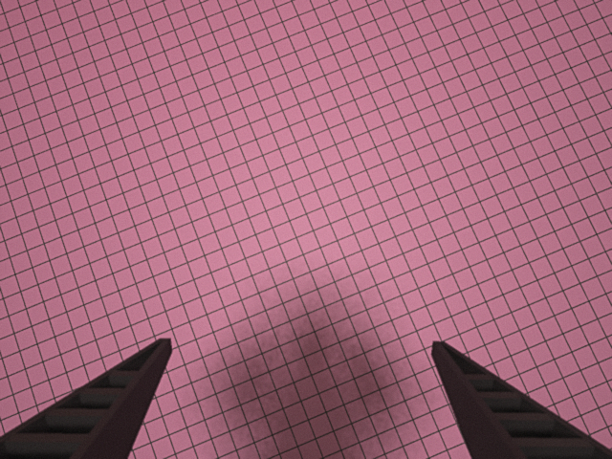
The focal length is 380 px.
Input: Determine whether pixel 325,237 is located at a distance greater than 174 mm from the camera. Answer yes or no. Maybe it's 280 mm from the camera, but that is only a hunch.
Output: Yes
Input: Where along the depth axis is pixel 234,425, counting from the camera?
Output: 247 mm
